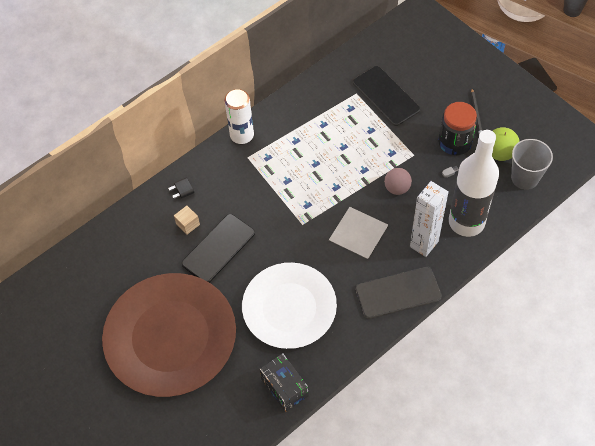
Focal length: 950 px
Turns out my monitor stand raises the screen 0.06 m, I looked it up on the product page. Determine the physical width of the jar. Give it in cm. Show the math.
Depth ≈ 198.1 cm
Endpoints: (441, 125), (474, 131)
Size in pixels = √((474 - 441)² + (131 - 125)²) = 34 px
Physical size = depth × size in pixels / focal length = 198.1 × 34 / 950 = 7.1 cm
